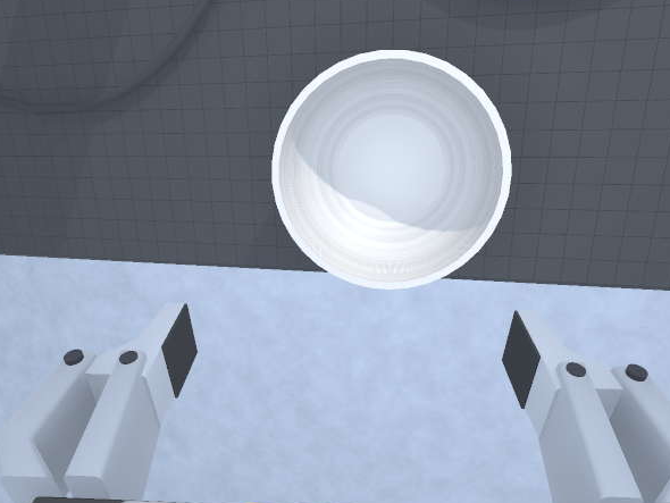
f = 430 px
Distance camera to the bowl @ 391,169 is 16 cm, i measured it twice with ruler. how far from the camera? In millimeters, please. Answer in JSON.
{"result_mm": 160}
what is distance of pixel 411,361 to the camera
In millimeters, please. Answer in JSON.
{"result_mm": 818}
